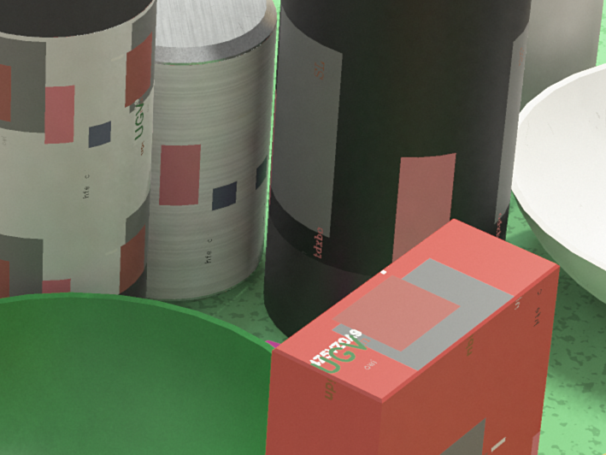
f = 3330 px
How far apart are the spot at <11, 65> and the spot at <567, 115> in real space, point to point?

Roughly 0.275 m.

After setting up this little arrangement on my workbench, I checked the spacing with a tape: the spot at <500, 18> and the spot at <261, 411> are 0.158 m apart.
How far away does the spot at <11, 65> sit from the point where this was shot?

Depth: 1.106 m.

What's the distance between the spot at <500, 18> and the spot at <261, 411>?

Straight line: 0.158 m.

